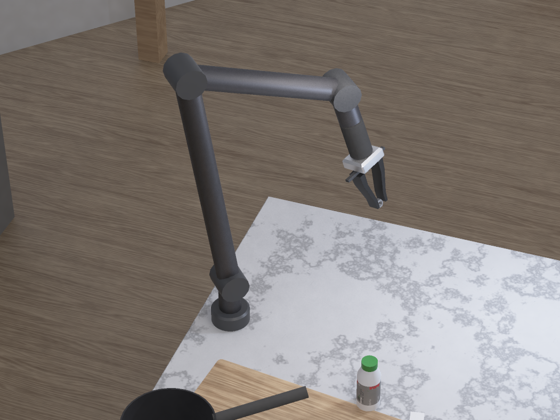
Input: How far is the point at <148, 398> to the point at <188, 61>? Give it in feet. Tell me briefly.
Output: Around 2 ft, point to point.
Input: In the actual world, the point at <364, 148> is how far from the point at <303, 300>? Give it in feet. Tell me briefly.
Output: My estimate is 1.2 ft.
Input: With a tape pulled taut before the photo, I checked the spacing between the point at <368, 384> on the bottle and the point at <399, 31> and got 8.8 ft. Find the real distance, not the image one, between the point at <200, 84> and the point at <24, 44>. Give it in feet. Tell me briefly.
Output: I get 8.9 ft.
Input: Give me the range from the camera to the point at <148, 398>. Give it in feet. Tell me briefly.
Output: 9.8 ft.
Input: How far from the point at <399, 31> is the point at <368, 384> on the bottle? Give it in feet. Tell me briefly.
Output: 8.8 ft
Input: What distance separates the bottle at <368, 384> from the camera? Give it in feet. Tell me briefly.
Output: The depth is 10 ft.
